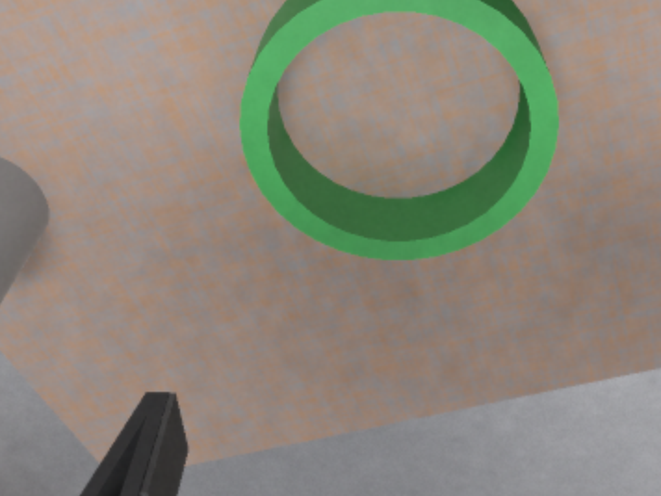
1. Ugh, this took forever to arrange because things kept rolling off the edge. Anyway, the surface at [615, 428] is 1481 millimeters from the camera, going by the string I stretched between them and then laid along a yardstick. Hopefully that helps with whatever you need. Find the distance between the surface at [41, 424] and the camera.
1571 millimeters
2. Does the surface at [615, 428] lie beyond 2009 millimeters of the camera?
no
